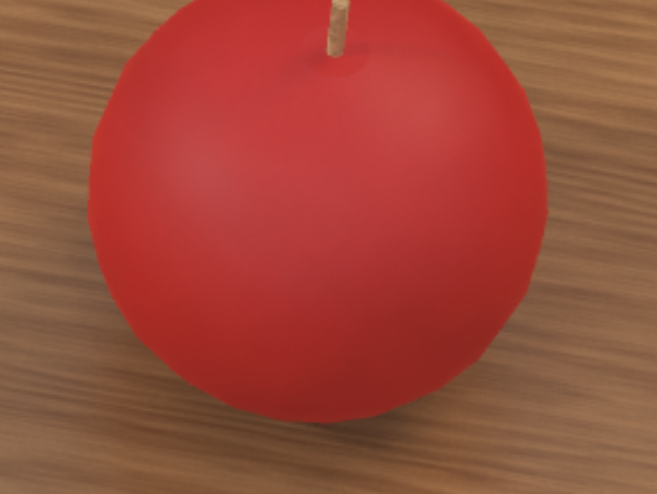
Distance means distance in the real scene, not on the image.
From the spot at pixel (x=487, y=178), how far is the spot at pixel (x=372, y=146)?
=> 0.019 m.
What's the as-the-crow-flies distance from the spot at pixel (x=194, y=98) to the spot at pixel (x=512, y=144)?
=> 0.047 m.
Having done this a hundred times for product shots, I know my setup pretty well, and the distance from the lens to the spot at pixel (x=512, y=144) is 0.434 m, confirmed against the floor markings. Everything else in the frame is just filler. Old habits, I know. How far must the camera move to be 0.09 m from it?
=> 0.344 m.
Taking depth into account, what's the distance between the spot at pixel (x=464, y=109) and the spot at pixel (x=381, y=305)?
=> 0.031 m.
